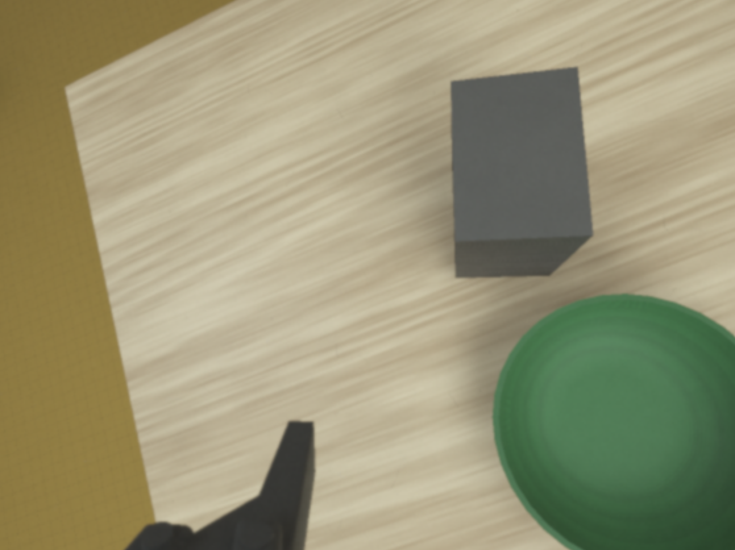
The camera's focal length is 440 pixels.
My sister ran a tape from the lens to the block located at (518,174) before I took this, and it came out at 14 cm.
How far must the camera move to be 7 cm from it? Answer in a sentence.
Going by the figure you gave, it's 7 cm.

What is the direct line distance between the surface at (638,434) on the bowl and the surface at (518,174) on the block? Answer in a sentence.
It comes to 11.5 cm.

